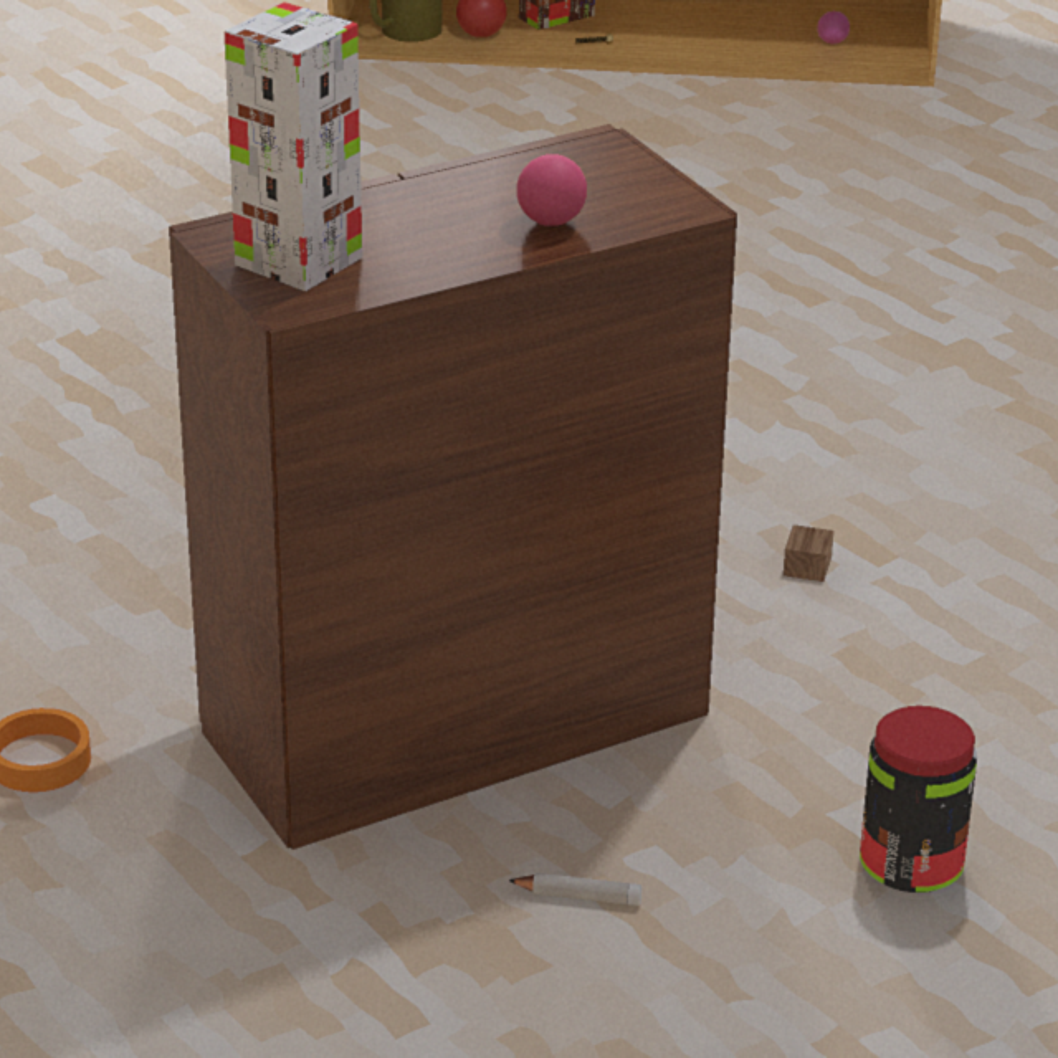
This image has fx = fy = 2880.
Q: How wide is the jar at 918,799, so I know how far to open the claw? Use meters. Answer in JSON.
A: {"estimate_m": 0.08}
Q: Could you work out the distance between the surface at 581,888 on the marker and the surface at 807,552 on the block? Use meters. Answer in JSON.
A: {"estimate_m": 0.53}
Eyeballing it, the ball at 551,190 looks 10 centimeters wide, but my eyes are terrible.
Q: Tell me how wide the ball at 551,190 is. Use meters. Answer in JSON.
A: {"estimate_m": 0.05}
